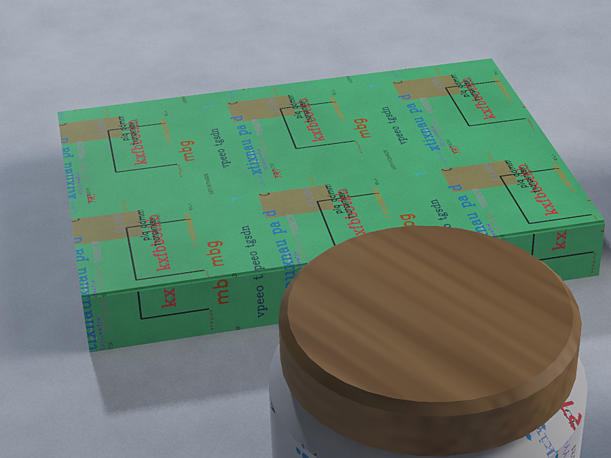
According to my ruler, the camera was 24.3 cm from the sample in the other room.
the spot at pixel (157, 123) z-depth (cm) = 55.8
